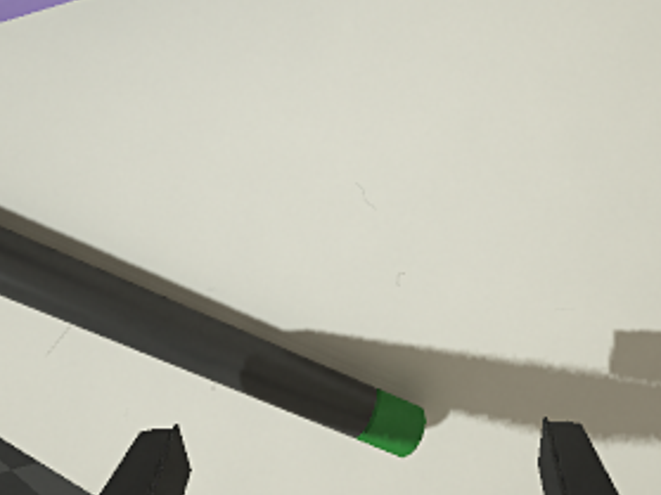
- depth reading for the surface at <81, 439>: 0.193 meters
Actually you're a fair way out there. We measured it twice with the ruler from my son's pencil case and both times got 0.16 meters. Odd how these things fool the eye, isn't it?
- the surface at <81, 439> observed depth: 0.16 meters
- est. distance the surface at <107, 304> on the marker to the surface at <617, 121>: 0.089 meters
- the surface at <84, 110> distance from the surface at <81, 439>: 0.081 meters
